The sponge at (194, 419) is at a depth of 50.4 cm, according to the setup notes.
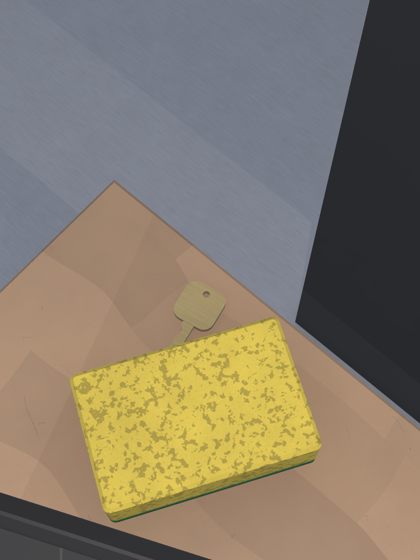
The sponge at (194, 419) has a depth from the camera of 50.4 cm.
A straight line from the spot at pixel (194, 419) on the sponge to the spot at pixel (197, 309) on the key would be 7.8 cm long.
